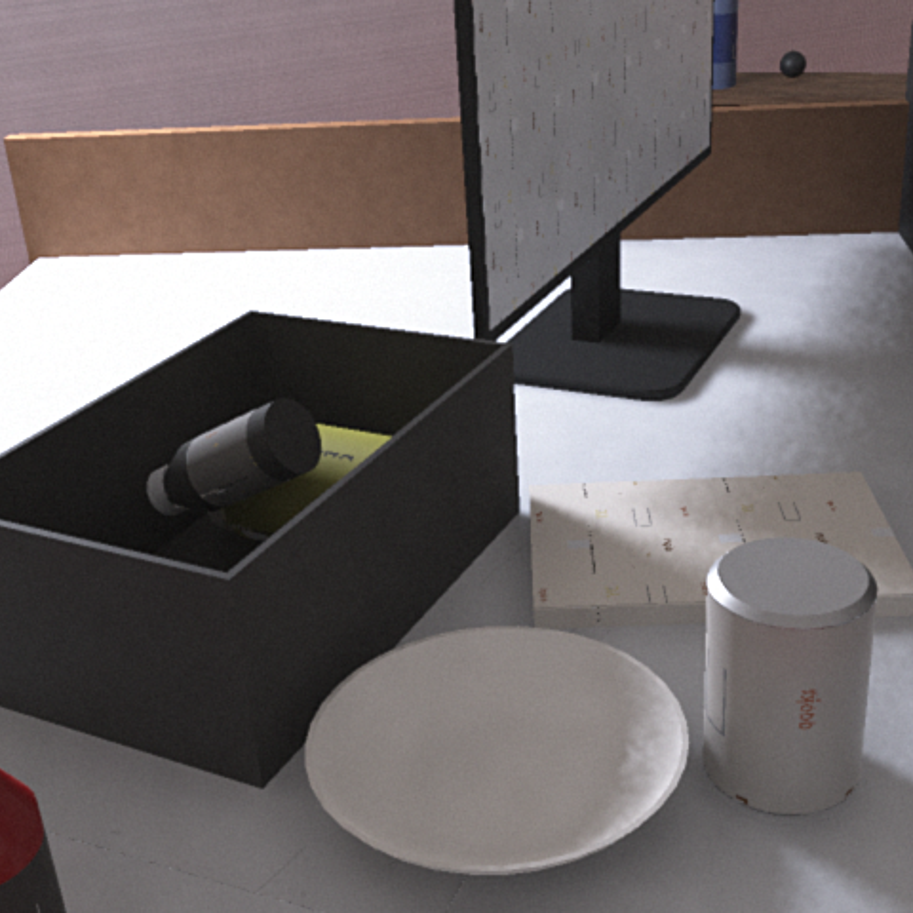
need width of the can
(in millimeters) 71 mm.
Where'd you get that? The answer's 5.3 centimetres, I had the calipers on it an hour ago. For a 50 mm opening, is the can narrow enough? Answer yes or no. No.
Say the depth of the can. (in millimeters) 427 mm.
